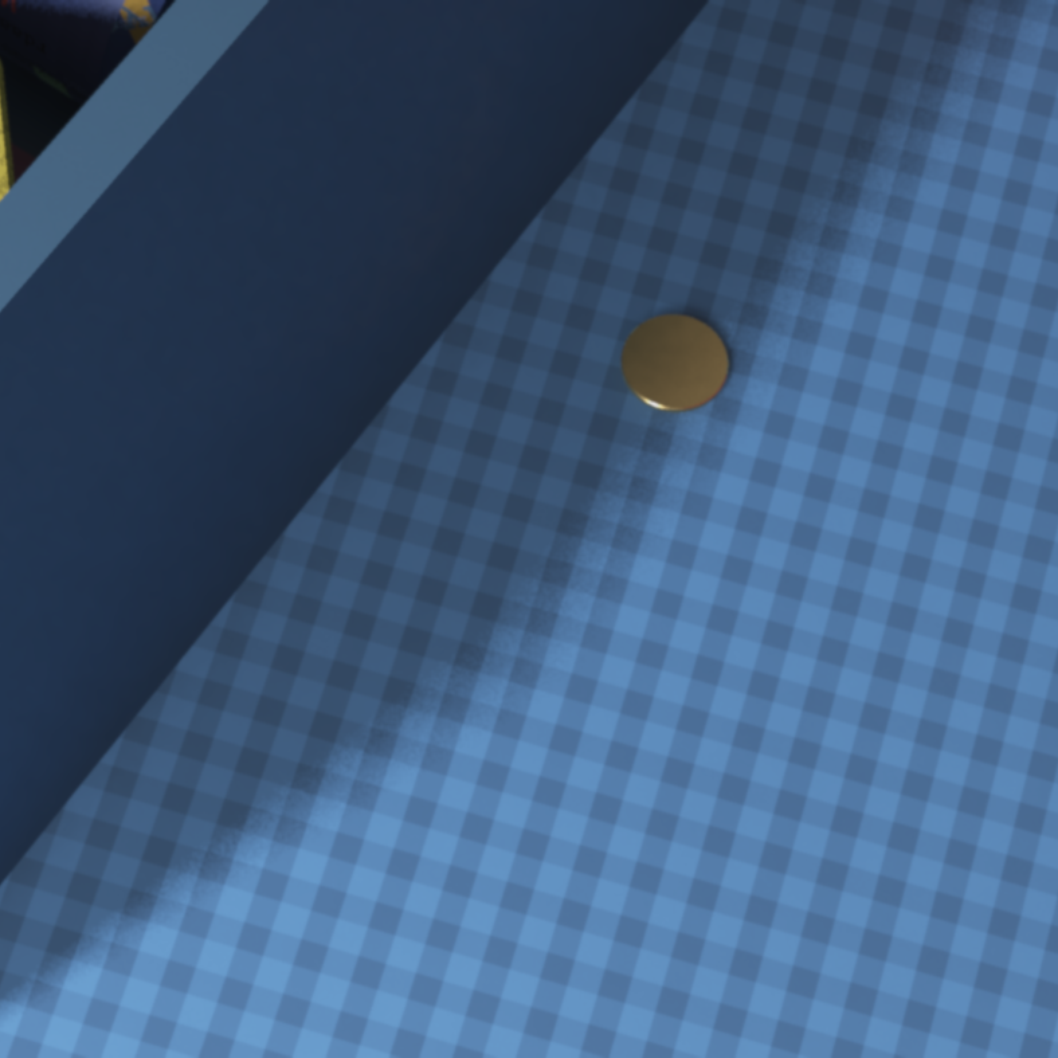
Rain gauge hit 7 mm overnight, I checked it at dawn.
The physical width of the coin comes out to 24 mm.
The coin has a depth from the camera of 872 mm.
